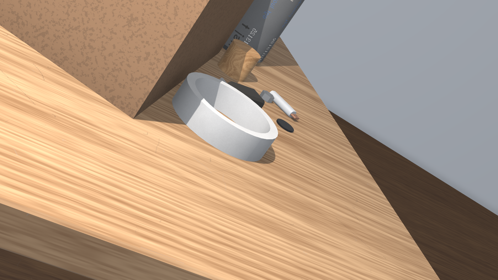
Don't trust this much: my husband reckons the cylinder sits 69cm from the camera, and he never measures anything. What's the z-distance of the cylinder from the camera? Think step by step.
True size: about 3.4 cm
Edge pixels: (225, 51), (252, 69)
Size in the image = sqrt((252 - 225)^2 + (69 - 51)^2) = 32 px
Focal length: about 780 px
Distance = focal length * true size / size in the image = 780 * 3.4 / 32 = 82.9 cm
